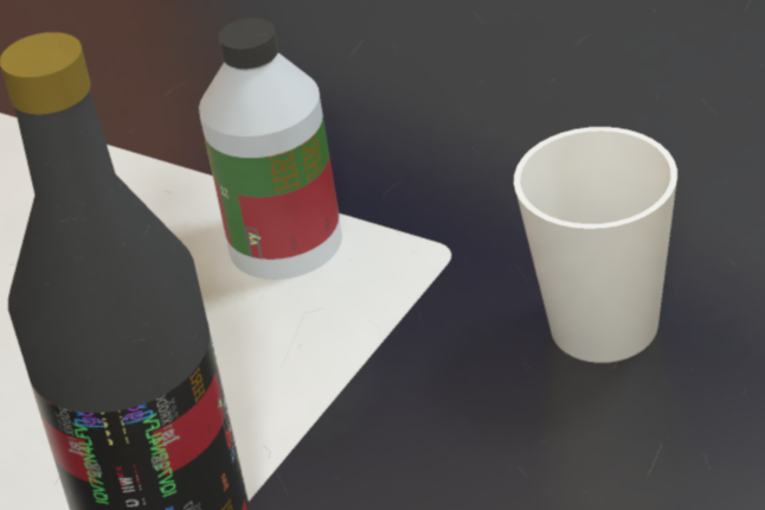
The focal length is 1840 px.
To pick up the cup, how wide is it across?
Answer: Roughly 7.2cm
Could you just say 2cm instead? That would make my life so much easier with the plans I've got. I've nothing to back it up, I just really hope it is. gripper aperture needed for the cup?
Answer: Roughly 7.2cm
